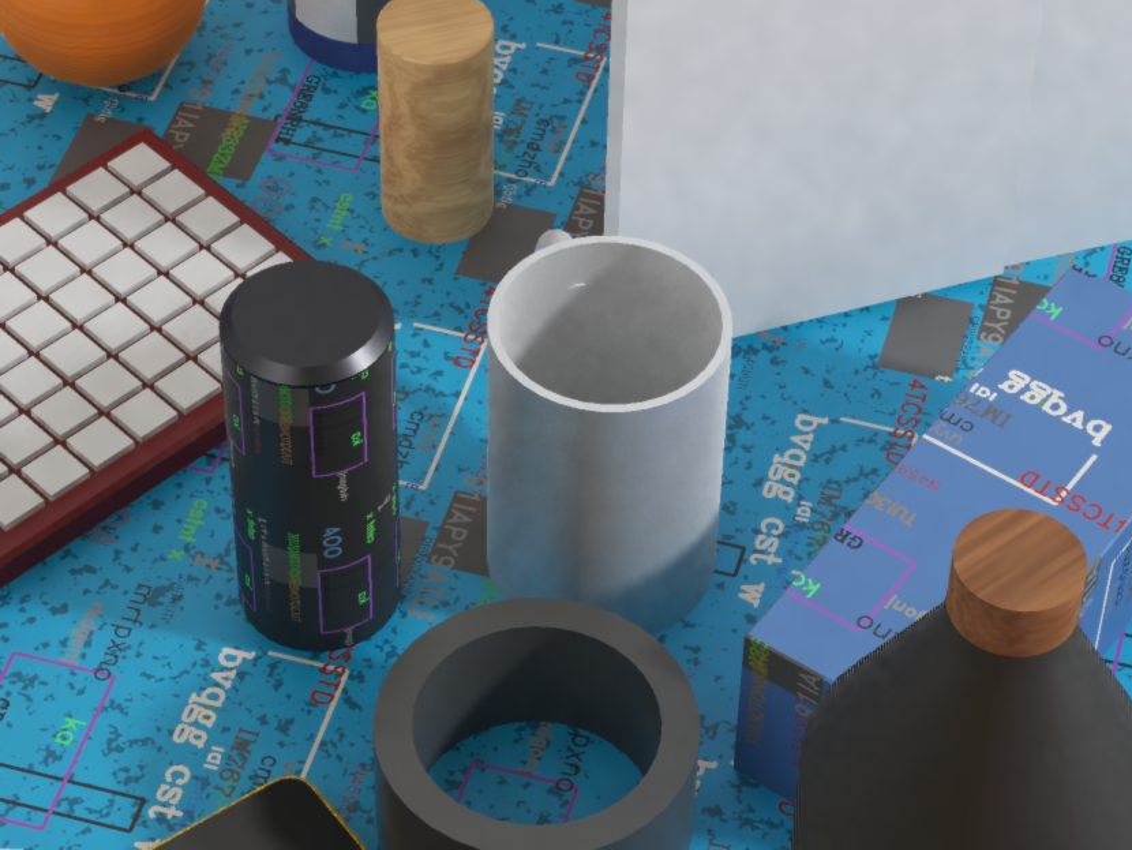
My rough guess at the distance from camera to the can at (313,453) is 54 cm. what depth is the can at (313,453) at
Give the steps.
Actual span ≈ 5.2 cm
Opposite edges: (228, 458), (397, 454)
Apparent span = √((397 − 228)² + (458 − 454)²) = 169 px
Focal length ≈ 3630 px
Distance = focal length × actual span ÷ apparent span = 3630 × 5.2 ÷ 169 = 111.7 cm
